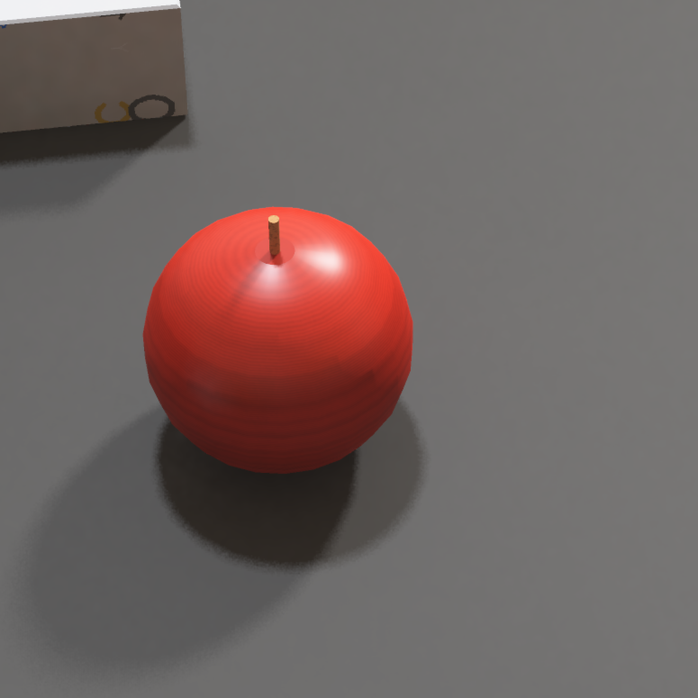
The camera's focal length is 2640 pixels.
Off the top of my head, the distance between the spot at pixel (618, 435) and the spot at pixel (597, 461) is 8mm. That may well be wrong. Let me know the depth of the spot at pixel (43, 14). 701mm
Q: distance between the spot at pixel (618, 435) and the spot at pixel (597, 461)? 10mm
